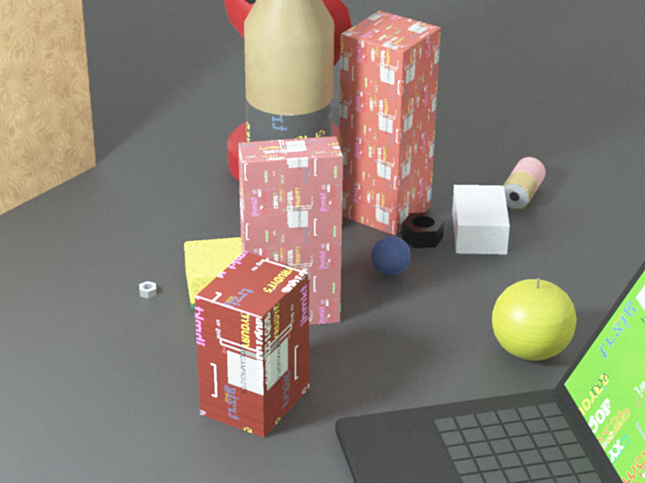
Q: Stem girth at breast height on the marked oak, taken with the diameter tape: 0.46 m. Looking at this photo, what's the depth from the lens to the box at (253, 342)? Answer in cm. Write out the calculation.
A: True span ~ 15.7 cm
Edge pixels: (252, 253), (252, 433)
Span in pixels = 433 - 253 = 180 px
Focal length ~ 1510 px
Depth = focal length * true span / span in pixels = 1510 * 15.7 / 180 = 131.7 cm
